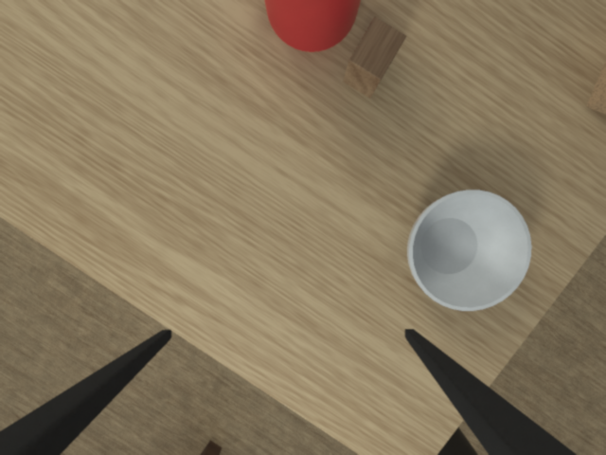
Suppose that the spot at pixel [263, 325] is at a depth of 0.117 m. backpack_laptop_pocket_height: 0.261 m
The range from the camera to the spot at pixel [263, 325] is 0.117 m.
